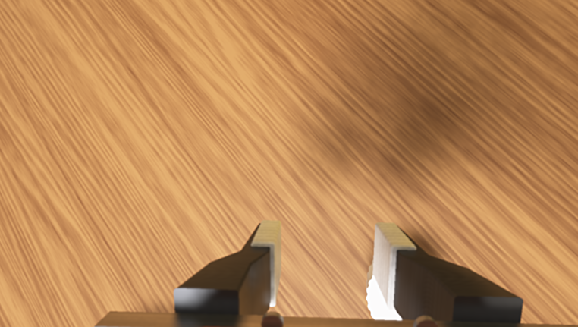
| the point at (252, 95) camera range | 8 inches |
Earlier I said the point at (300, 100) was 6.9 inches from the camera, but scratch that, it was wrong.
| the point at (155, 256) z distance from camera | 8.8 inches |
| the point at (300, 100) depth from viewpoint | 7.5 inches |
